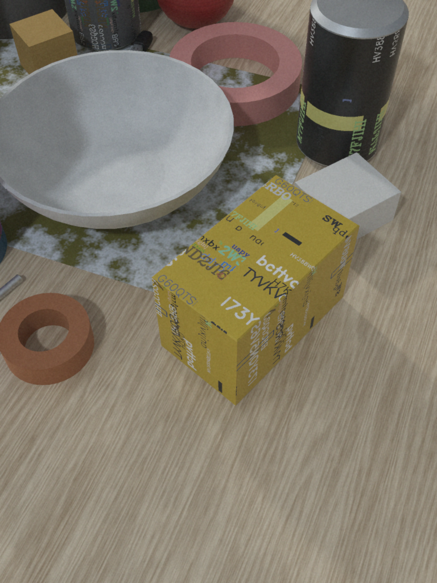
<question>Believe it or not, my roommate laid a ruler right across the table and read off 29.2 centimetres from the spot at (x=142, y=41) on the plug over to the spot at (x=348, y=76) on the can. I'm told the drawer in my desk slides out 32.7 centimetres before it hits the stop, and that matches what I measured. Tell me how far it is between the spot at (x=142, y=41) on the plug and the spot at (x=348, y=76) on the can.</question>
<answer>29.2 centimetres</answer>
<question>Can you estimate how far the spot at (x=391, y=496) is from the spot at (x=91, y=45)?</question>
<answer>~57.8 centimetres</answer>
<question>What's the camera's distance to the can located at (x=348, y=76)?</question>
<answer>~57.7 centimetres</answer>
